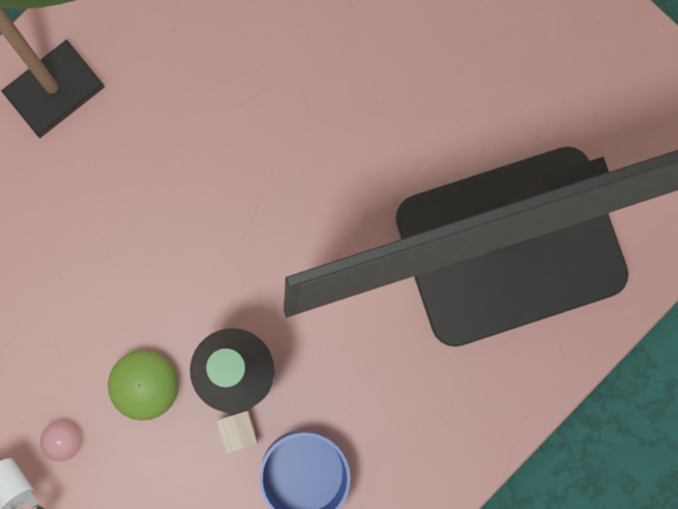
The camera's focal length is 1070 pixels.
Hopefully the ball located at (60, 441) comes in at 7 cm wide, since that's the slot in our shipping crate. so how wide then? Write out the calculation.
Distance ≈ 110.1 cm
Edges: (40, 441), (81, 441)
Span in pixels = 81 − 40 = 41 px
Real span = distance × span in pixels ÷ focal length = 110.1 × 41 ÷ 1070 = 4.2 cm
